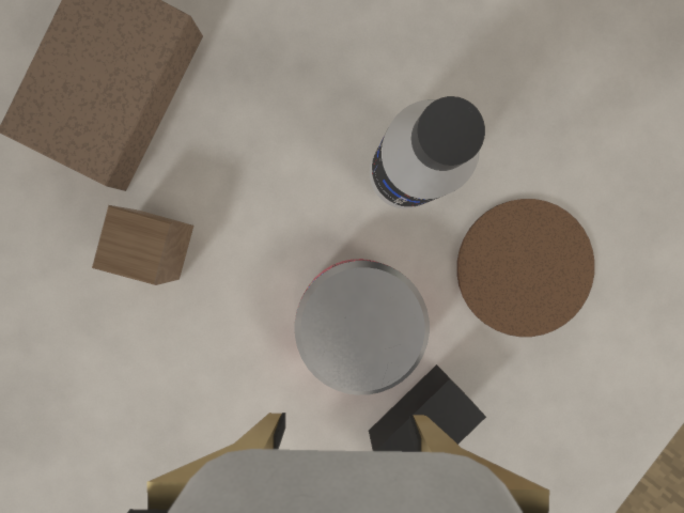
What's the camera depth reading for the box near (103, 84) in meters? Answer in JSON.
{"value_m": 0.24}
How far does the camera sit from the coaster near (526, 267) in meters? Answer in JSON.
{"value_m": 0.27}
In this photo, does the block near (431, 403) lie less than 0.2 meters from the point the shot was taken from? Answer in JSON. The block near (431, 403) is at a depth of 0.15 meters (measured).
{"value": true}
